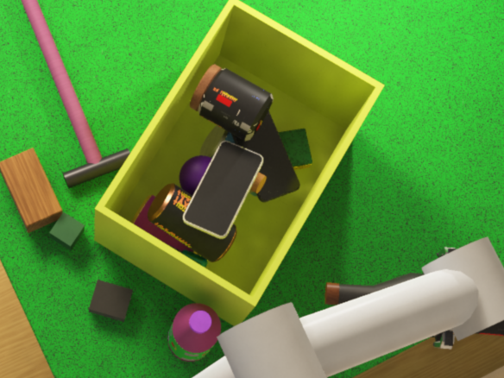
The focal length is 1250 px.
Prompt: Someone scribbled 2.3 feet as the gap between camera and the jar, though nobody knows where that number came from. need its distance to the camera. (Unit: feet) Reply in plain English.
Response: It's about 5.9 feet away.

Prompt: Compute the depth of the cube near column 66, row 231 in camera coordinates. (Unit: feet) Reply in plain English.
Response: Roughly 6.3 feet from the viewpoint.

